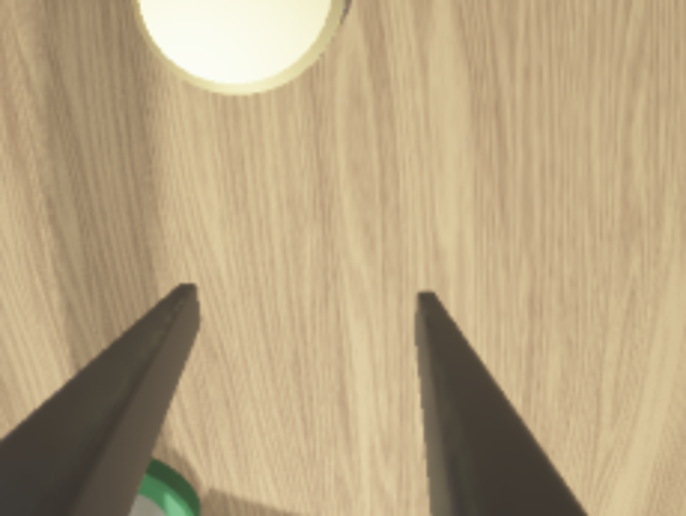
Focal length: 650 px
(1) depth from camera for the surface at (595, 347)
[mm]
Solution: About 356 mm
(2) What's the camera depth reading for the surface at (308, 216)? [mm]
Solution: About 329 mm
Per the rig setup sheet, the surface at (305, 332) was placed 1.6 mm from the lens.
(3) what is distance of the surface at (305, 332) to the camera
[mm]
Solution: It looks closer to 357 mm, so I'd double-check that 1.6 mm.
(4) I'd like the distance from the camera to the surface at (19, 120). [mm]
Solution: About 313 mm
